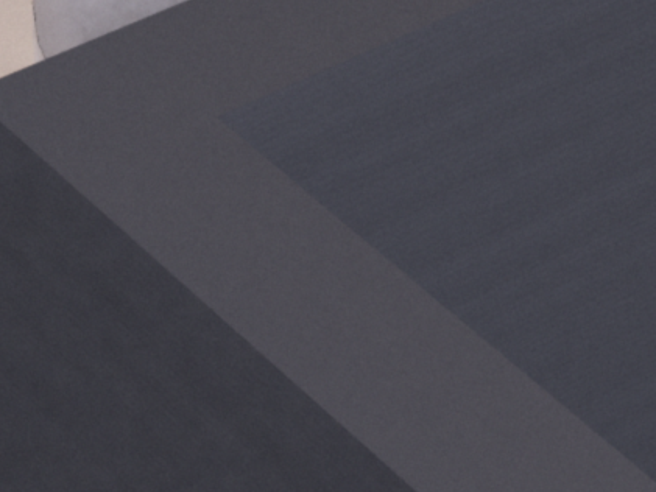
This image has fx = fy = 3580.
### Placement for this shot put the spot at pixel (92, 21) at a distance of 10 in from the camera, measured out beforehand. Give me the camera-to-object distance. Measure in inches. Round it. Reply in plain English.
Seen from the camera, the spot at pixel (92, 21) lies at a depth of 10 in.

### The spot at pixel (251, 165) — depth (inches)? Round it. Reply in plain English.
The z-distance from the camera to the spot at pixel (251, 165) is 6 in.

